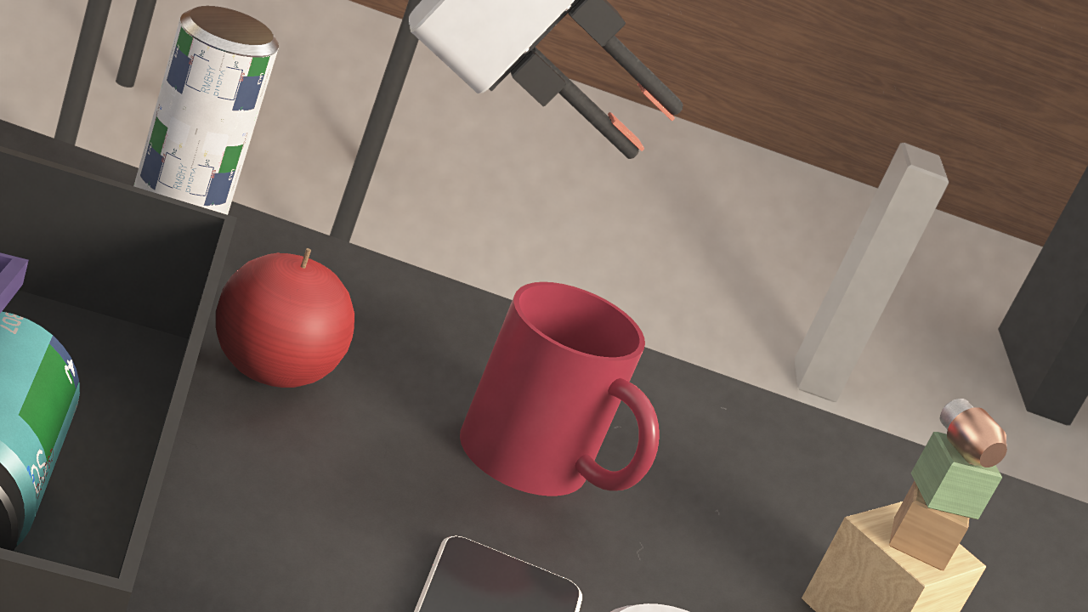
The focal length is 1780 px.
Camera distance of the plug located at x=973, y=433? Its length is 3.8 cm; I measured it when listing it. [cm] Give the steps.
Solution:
Physical span = 3.8 cm (your figure)
Edges: (946, 404), (1000, 462)
Span in pixels = √((1000 − 946)² + (462 − 404)²) = 79 px
Distance from the camera = focal length × physical span ÷ span in pixels = 1780 × 3.8 ÷ 79 = 85.6 cm
